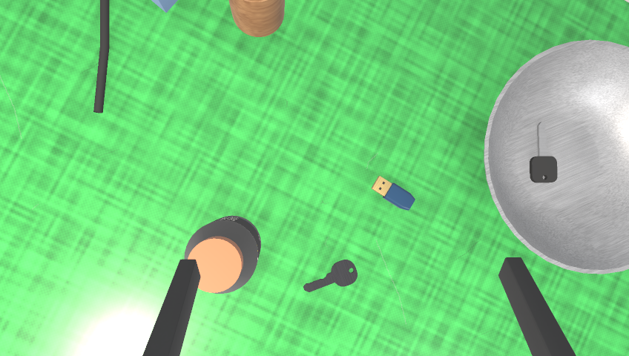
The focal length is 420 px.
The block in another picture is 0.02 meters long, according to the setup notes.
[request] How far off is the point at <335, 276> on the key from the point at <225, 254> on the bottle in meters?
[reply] ~0.12 meters.
